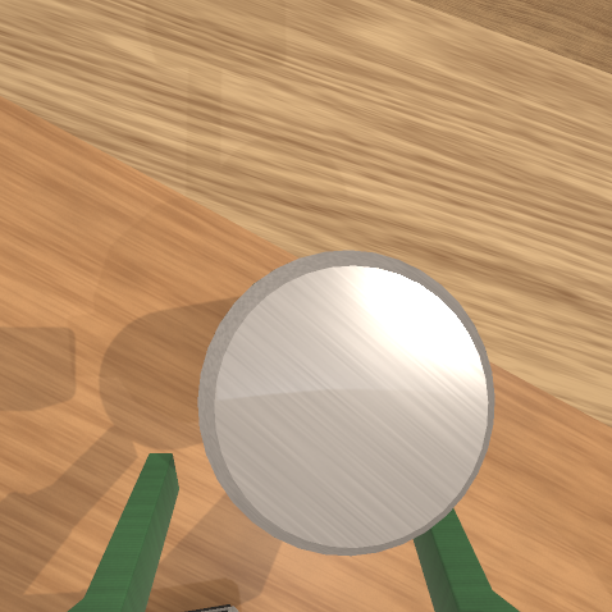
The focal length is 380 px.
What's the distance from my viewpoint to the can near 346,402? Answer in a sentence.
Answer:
The can near 346,402 sits about 8.1 centimeters away.
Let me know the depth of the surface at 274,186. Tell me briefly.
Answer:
Maybe 20.2 centimeters.
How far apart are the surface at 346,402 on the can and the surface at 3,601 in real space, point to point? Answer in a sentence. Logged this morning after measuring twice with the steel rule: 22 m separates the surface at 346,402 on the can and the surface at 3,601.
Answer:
Roughly 22.3 centimeters. The 22 m figure must have the wrong number or unit.
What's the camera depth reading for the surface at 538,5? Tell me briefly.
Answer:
Roughly 105.7 centimeters from the viewpoint.
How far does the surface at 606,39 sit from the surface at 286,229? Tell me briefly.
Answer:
About 142 centimeters, straight-line.
